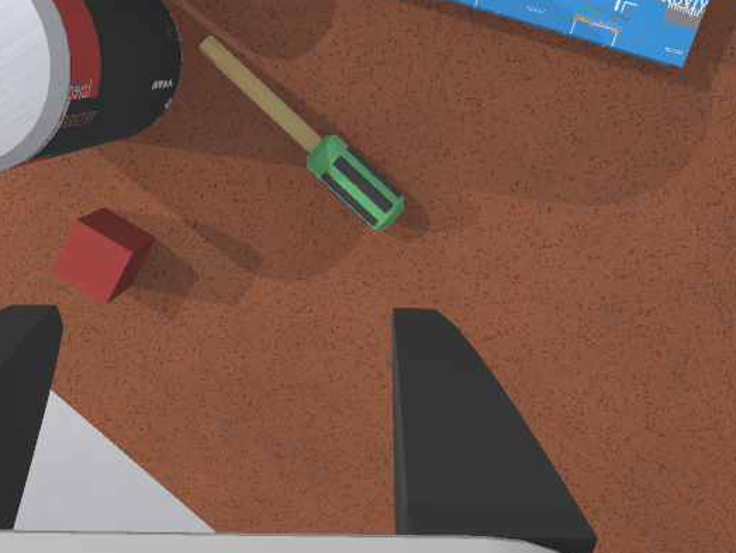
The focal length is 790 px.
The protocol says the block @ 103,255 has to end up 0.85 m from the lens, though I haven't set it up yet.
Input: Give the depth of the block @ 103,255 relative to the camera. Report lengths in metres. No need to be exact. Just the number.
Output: 0.34
